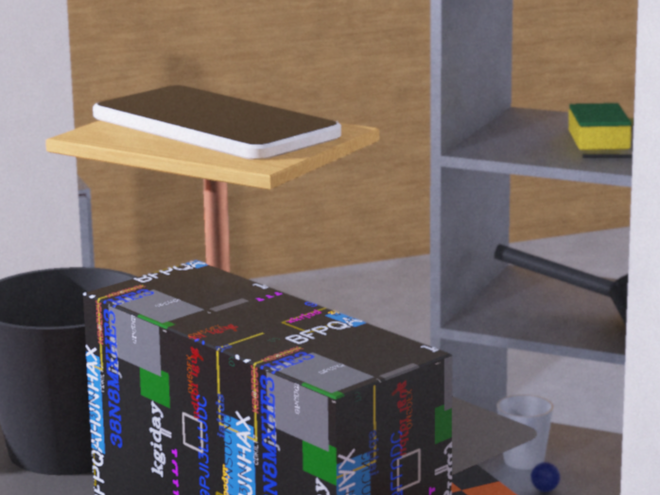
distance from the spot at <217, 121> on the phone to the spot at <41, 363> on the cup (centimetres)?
19.8 cm
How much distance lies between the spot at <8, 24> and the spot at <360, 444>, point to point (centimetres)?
78.8 cm
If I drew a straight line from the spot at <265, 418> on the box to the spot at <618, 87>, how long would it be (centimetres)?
354.1 cm
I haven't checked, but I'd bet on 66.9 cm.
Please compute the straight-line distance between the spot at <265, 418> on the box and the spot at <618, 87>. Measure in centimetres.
354.1 cm
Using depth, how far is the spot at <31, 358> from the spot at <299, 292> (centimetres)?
305.8 cm
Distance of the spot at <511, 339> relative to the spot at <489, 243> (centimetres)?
22 cm
